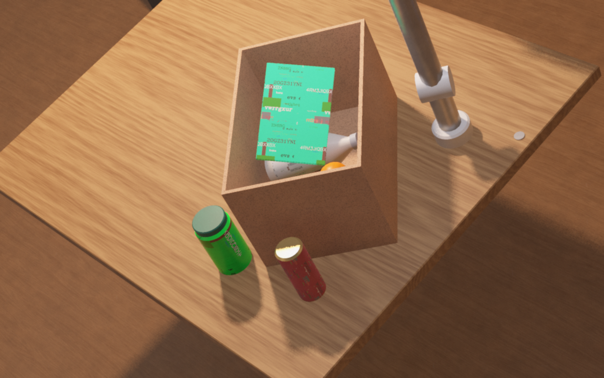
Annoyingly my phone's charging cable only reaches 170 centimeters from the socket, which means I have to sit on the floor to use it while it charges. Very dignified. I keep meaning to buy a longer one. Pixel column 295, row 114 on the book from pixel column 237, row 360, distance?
The distance is about 109 centimeters.
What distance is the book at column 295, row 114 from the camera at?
It's 232 centimeters away.
